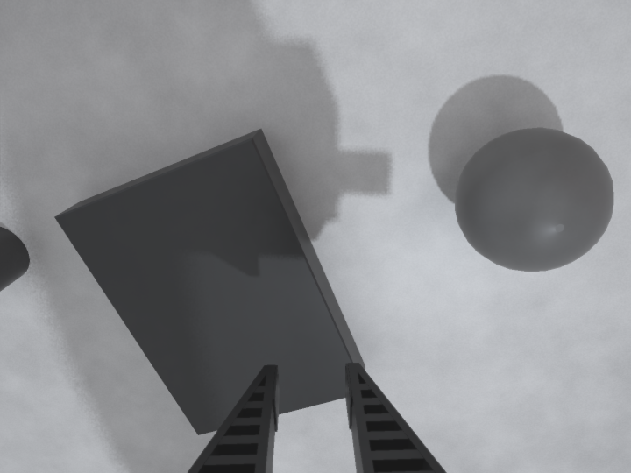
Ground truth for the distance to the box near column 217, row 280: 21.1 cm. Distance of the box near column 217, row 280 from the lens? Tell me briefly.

That's 21.1 cm.

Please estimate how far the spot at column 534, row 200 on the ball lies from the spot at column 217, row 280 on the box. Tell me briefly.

Straight line: 13.8 cm.

